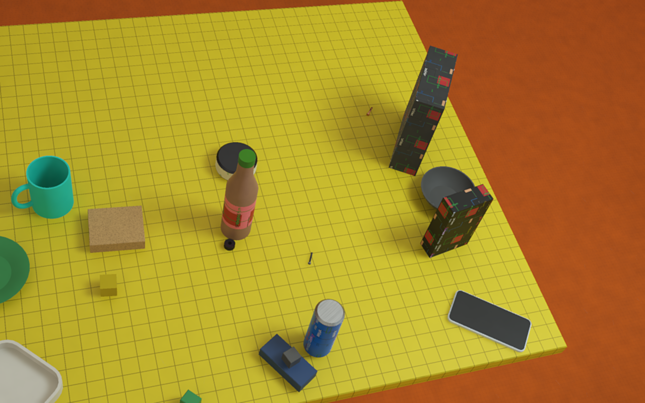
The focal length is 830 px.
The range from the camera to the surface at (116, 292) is 151 cm.
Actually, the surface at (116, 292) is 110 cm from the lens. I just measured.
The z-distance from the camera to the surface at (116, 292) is 110 cm.
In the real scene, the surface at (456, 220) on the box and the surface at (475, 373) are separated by 76 cm, point to point.
